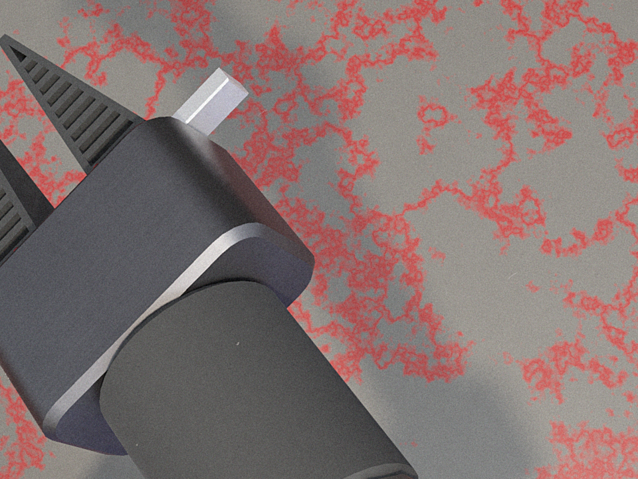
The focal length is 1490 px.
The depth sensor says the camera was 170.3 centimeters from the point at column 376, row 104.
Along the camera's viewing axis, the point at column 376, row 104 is 170.3 centimeters out.
